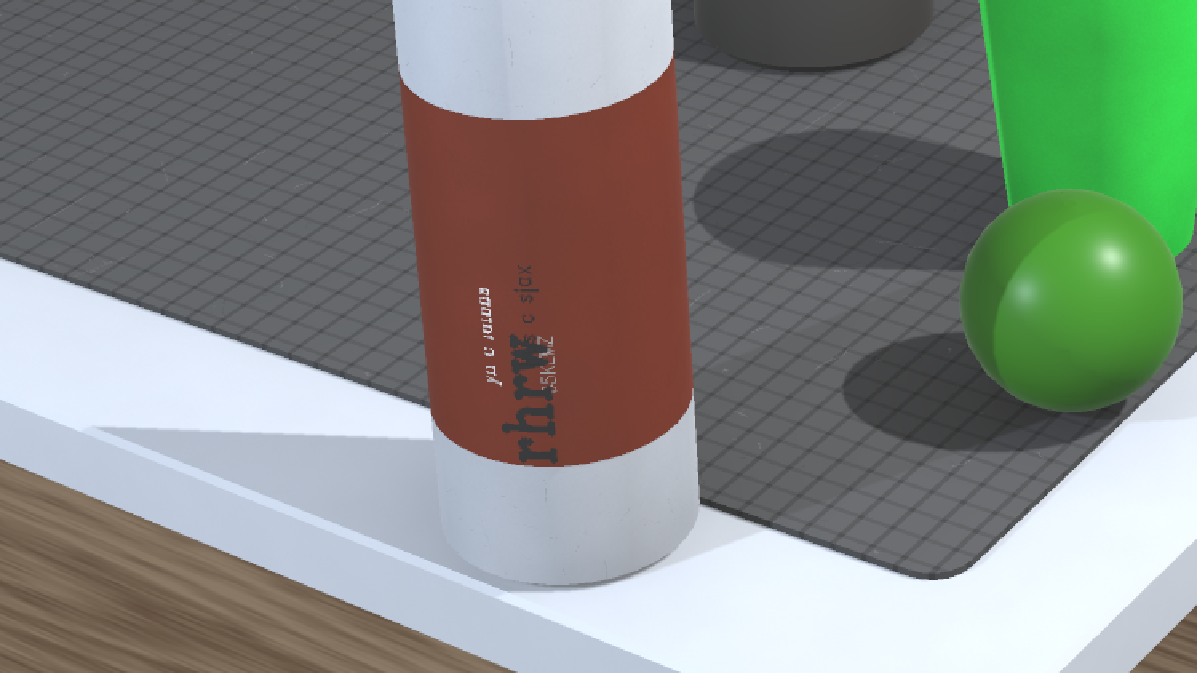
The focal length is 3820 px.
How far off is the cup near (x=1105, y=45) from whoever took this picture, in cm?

117.7 centimetres

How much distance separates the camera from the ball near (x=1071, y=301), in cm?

111.4 centimetres

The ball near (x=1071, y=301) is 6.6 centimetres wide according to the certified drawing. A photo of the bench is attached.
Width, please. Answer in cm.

6.6 centimetres

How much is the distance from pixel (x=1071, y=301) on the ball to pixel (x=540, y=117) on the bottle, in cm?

18.8 centimetres

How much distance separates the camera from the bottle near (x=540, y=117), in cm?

102.3 centimetres

